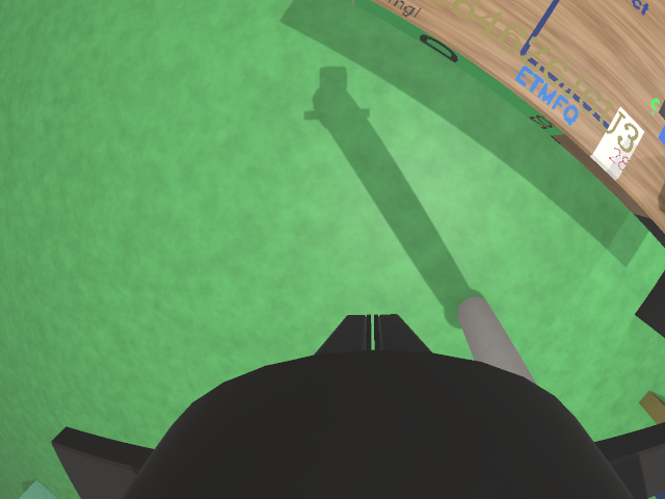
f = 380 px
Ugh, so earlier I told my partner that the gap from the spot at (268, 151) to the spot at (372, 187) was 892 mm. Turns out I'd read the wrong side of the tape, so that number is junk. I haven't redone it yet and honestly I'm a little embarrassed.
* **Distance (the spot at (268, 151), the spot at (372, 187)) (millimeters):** 273
